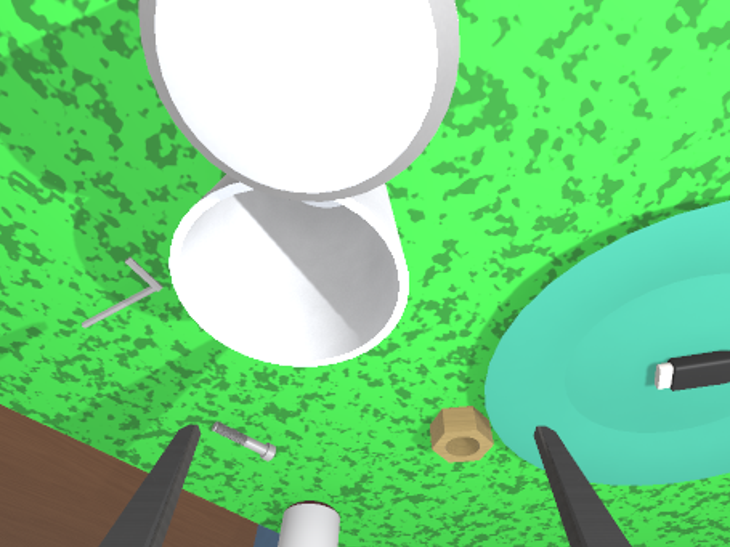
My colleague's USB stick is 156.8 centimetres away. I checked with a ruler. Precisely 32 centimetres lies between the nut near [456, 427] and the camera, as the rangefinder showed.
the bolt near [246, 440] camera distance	35.4 centimetres.
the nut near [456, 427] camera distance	32 centimetres.
